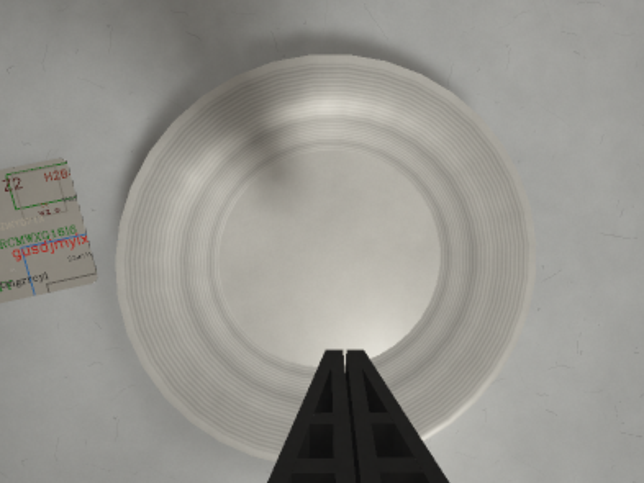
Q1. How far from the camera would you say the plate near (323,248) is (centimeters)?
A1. 19.5 centimeters

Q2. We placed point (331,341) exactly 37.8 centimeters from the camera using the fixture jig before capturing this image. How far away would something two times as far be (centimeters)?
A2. 75.6 centimeters

